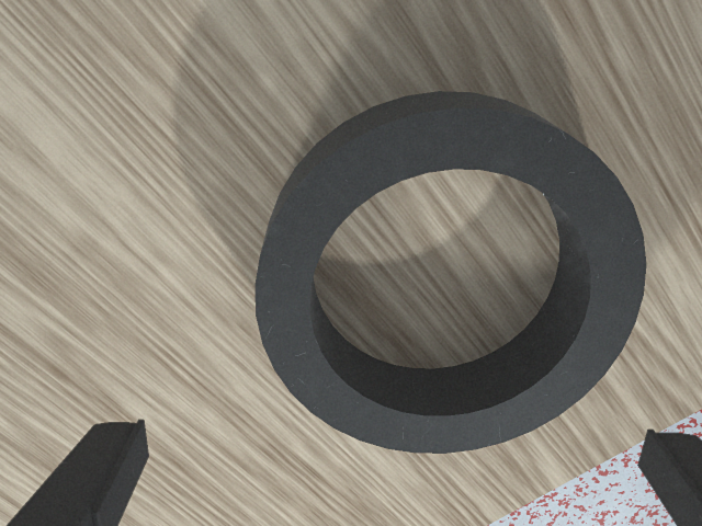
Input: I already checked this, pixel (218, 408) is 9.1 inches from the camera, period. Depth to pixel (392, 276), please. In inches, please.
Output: approx. 8.2 inches
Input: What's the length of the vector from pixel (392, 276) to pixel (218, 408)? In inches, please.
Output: approx. 3.5 inches
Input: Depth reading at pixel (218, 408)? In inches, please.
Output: 9.1 inches
